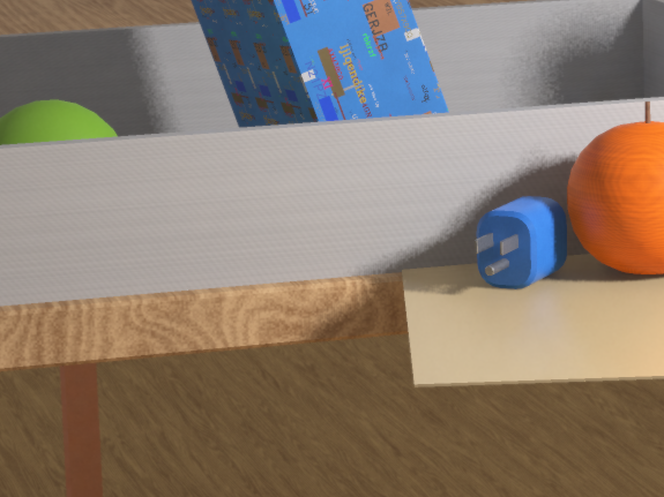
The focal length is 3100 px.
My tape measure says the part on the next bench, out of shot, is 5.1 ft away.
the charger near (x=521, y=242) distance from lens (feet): 4.7
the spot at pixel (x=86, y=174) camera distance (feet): 4.8
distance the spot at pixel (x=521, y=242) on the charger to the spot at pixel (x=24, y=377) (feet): 10.6
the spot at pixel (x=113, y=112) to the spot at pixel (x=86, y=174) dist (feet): 1.3
